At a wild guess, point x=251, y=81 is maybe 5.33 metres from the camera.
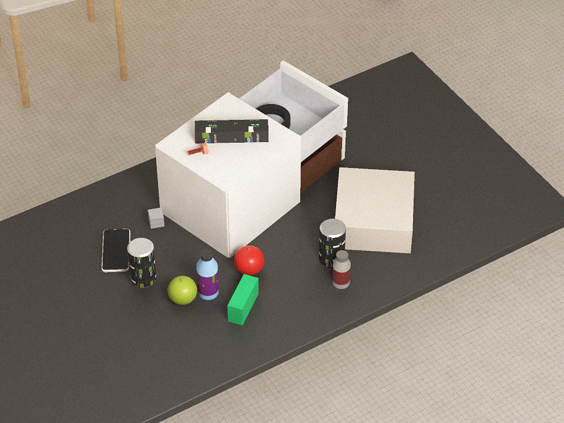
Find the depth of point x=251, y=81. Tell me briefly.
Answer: Seen from the camera, point x=251, y=81 lies at a depth of 5.94 metres.
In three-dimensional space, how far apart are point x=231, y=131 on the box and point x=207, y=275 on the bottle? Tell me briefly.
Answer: Point x=231, y=131 on the box and point x=207, y=275 on the bottle are 0.38 metres apart.
